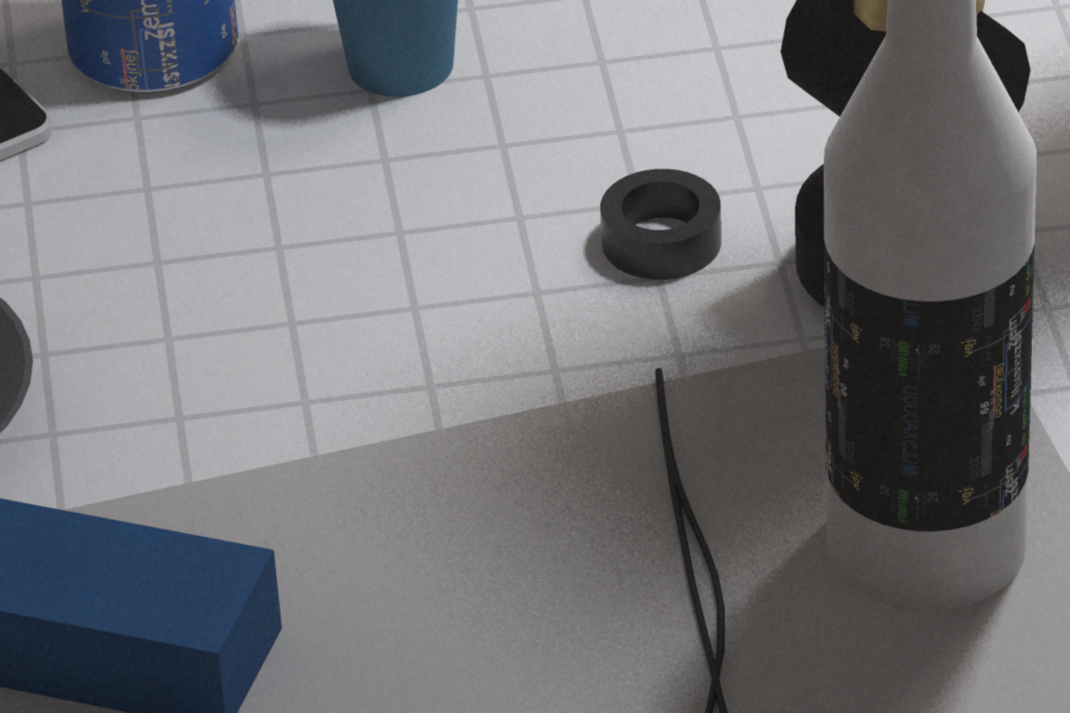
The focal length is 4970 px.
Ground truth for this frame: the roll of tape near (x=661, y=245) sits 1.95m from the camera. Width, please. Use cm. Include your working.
Distance ≈ 195.0 cm (given)
Edge pixels: (601, 223), (721, 223)
Size in the image = 721 - 601 = 120 px
Real size = distance × size in the image / focal length = 195.0 × 120 / 4970 = 4.7 cm
